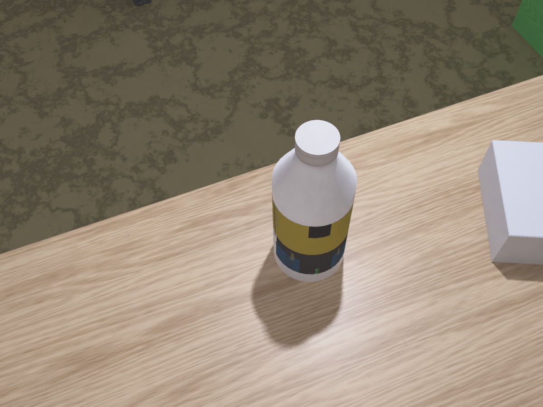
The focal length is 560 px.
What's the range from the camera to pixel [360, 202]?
532 mm.

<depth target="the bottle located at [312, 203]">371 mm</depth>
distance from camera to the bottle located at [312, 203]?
371 mm.

